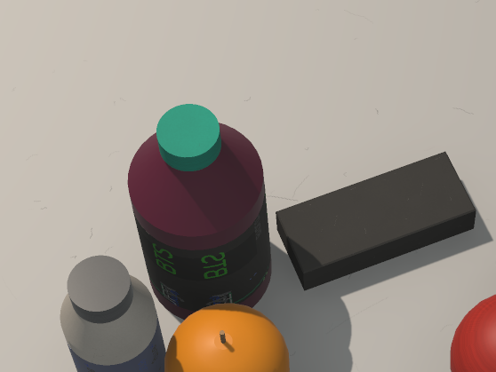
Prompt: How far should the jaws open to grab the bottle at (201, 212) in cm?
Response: approximately 6.5cm

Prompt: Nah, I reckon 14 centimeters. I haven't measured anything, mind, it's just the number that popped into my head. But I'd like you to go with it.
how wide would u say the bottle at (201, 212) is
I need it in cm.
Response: approximately 6.5cm

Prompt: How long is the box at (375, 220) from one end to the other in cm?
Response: approximately 10.4cm

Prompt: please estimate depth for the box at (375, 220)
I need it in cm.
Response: approximately 88.9cm

